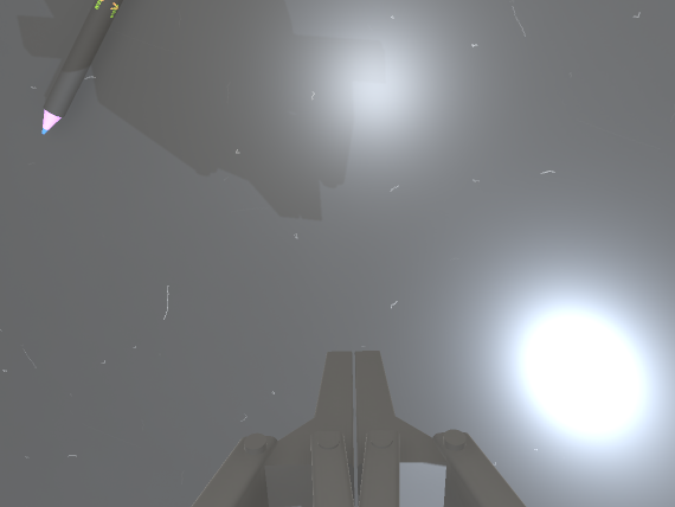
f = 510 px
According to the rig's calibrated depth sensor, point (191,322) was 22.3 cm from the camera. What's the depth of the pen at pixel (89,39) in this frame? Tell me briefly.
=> The depth is 19 cm.
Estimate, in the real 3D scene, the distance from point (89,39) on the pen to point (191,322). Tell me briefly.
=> It comes to 11.7 cm.
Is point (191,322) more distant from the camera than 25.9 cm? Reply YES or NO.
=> NO
